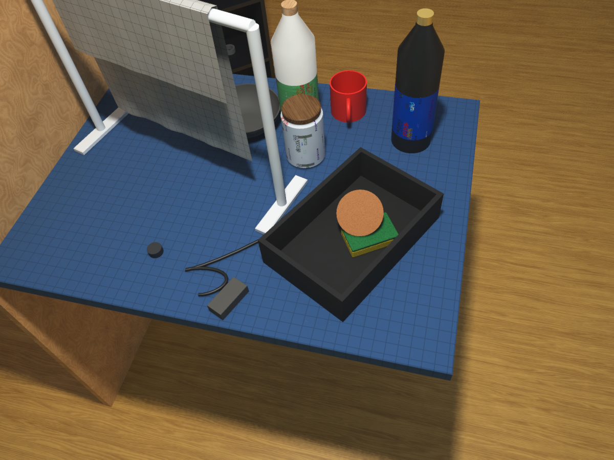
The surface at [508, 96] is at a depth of 238.6 cm.
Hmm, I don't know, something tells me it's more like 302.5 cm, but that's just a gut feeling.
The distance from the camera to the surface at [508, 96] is 238.6 cm.
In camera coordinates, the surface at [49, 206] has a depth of 118 cm.
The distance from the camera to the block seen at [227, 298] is 98.7 cm.
